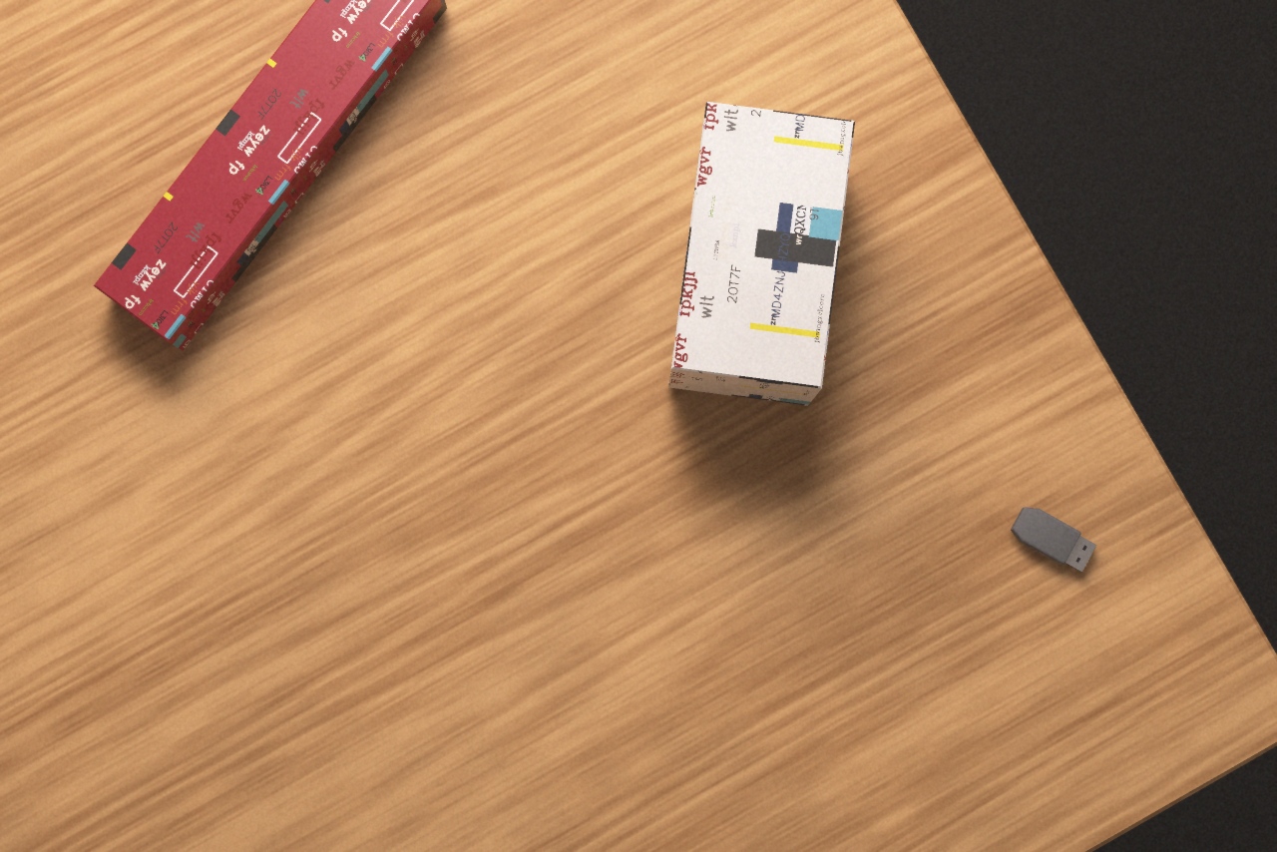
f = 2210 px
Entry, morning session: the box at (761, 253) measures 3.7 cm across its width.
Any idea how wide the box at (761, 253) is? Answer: 3.7 cm.
